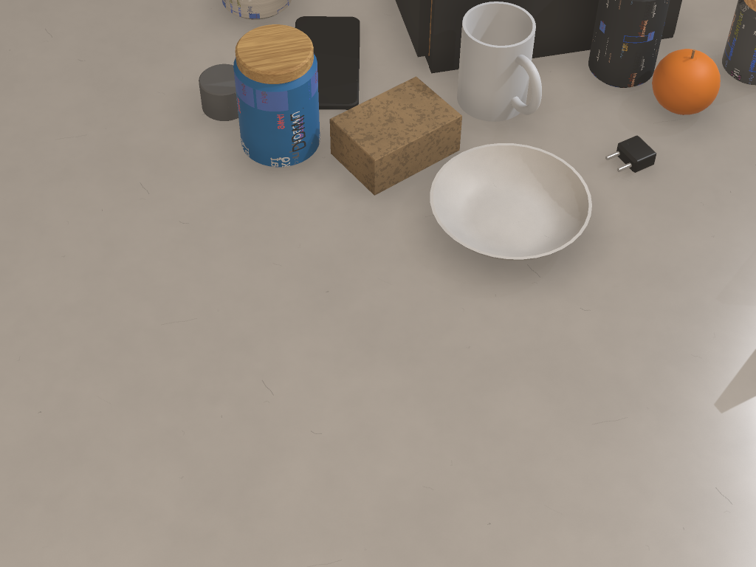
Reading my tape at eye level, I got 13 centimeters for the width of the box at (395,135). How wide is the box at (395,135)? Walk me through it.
Physical size: about 13.0 cm (as stated)
So the width is 13.0 cm.
